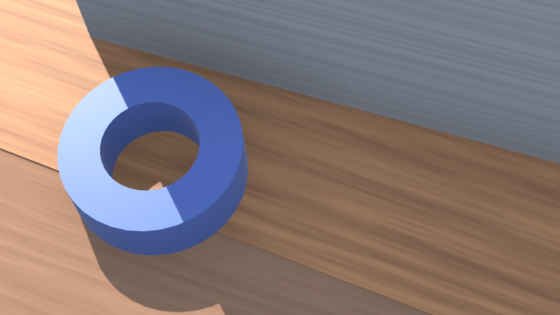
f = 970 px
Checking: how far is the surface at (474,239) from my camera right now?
12 inches

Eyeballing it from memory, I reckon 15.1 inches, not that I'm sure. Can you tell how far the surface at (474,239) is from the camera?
12 inches

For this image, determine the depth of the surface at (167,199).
11.7 inches

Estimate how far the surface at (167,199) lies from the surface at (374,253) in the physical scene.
2.6 inches

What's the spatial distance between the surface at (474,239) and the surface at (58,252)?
5.2 inches

